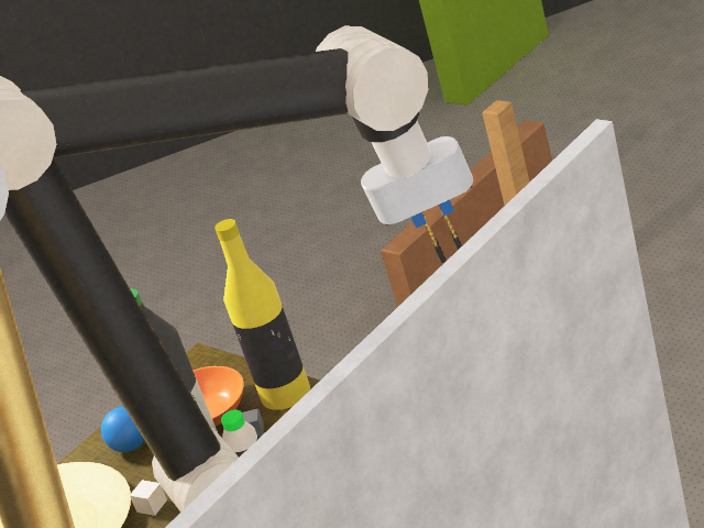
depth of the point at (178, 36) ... 4.54 metres
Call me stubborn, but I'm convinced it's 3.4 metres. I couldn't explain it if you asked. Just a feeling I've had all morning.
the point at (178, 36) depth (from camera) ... 4.54 metres
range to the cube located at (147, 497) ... 2.05 metres
